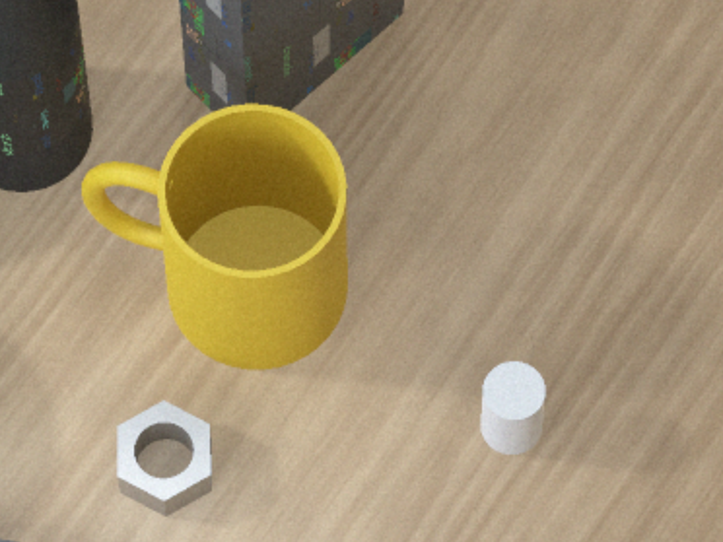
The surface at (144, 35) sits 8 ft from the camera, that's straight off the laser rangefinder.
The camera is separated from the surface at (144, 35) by 8 ft.
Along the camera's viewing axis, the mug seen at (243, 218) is 8 ft out.
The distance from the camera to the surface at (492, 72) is 8 ft.
